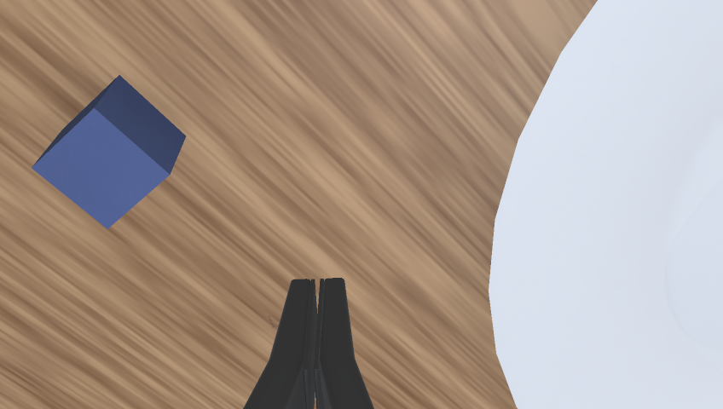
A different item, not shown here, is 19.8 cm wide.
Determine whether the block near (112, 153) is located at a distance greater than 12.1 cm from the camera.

Yep.

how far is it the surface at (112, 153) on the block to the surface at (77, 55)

Somewhere around 2.7 cm.

